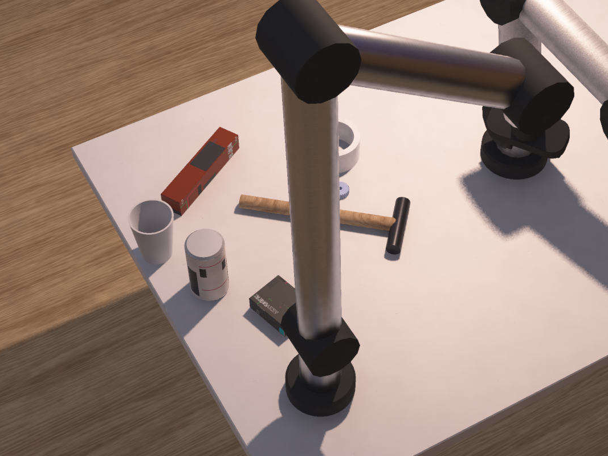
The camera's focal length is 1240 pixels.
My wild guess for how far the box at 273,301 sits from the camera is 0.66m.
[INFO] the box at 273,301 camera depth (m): 2.06
